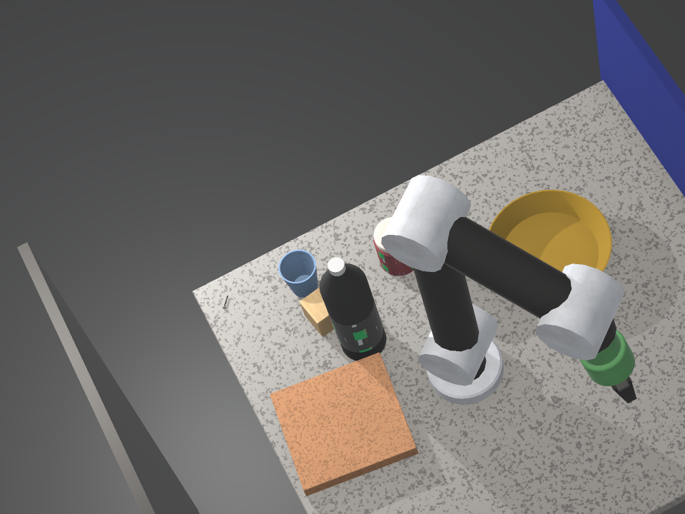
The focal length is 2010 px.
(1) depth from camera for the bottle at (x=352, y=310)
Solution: Roughly 3.62 m.
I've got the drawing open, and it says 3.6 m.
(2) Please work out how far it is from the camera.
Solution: 3.6 m.
